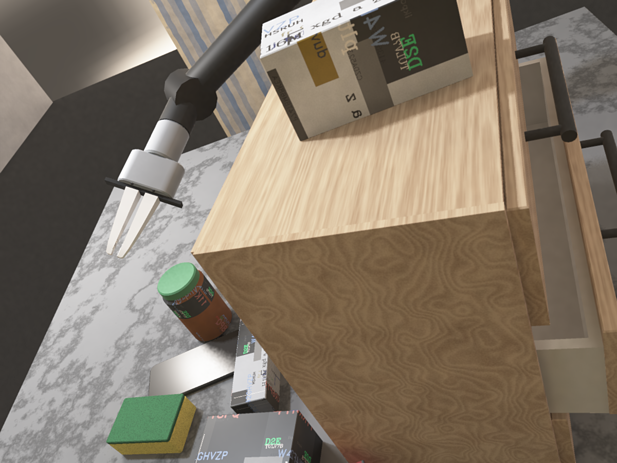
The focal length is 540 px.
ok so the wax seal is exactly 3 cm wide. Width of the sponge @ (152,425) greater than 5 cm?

yes

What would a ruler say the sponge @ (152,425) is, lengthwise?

Maybe 11 cm.

